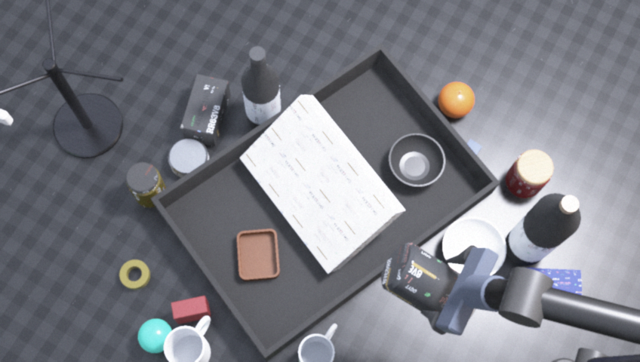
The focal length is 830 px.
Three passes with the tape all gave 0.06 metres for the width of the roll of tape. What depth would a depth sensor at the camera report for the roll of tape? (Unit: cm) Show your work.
Real span = 6.0 cm (your figure)
Edges: (120, 274), (149, 274)
Span in pixels = 149 - 120 = 29 px
Depth = focal length * real span / span in pixels = 830 * 6.0 / 29 = 171.7 cm
